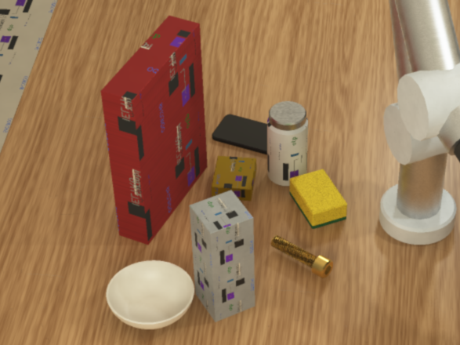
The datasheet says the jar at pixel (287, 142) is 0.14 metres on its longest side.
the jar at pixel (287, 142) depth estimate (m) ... 1.96
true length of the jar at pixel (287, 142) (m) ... 0.14
